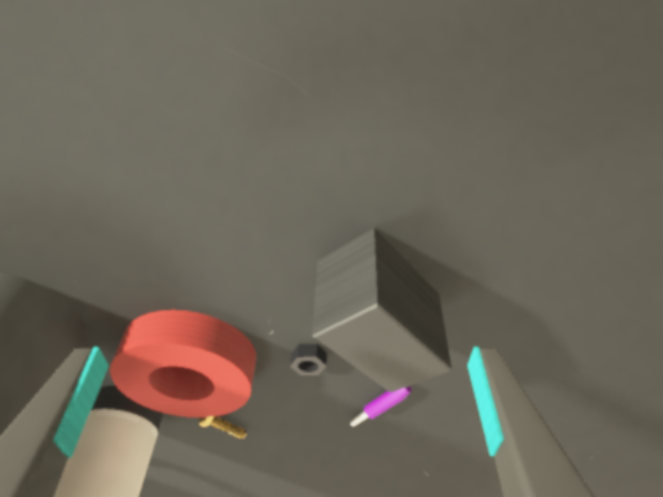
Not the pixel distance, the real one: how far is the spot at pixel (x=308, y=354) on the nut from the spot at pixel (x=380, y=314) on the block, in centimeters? 8.5 cm
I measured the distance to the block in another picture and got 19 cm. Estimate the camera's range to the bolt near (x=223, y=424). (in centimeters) 28.8 cm
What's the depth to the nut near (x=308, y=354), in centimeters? 23.2 cm
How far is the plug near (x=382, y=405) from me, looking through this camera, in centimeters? 26.3 cm
